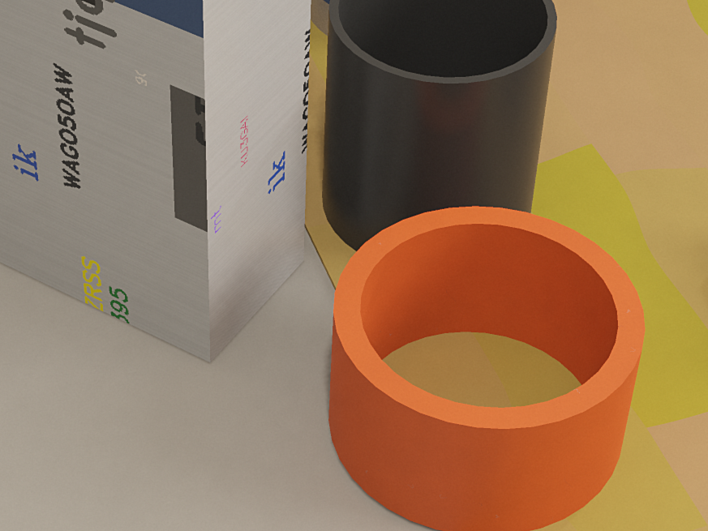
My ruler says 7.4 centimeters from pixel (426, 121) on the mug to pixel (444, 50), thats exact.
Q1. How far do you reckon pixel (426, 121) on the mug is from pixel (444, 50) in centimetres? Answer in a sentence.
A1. I get 7.4 centimeters.

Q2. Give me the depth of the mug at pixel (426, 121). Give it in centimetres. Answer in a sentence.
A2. The camera is 60.4 centimeters from the mug at pixel (426, 121).

